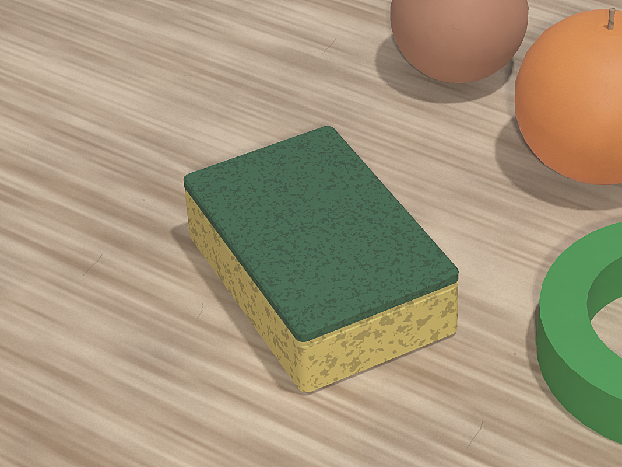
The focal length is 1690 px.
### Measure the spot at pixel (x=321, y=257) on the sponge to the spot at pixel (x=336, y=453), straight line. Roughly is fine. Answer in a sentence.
The straight-line distance between the spot at pixel (x=321, y=257) on the sponge and the spot at pixel (x=336, y=453) is 0.08 m.

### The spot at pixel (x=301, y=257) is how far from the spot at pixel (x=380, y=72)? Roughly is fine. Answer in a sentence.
A straight line from the spot at pixel (x=380, y=72) to the spot at pixel (x=301, y=257) would be 0.18 m long.

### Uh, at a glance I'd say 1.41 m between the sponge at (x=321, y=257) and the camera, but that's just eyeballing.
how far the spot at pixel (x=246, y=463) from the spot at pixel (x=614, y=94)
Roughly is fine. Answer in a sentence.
As the crow flies, the spot at pixel (x=246, y=463) to the spot at pixel (x=614, y=94) is 0.22 m.

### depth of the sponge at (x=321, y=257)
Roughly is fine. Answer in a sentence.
Seen from the camera, the sponge at (x=321, y=257) lies at a depth of 0.69 m.

